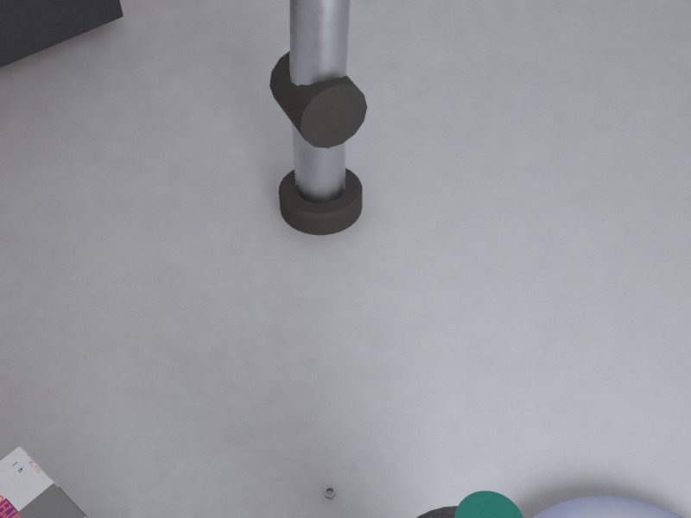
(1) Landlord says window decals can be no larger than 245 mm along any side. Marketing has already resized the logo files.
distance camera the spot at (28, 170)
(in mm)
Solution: 950 mm
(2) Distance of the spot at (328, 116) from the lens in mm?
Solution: 753 mm
